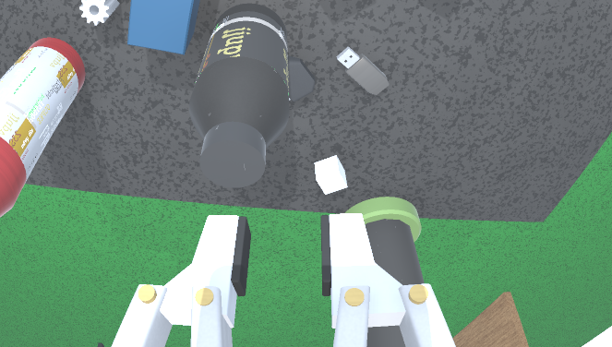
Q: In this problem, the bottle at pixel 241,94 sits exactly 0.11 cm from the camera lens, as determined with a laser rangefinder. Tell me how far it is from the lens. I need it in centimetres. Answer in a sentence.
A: Roughly 18.3 cm. The 0.11 cm figure must have the wrong number or unit.
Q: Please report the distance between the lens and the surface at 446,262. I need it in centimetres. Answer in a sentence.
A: The surface at 446,262 sits about 196 cm away.
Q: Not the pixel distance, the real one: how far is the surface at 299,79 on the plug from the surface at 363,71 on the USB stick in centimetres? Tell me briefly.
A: 4.8 cm
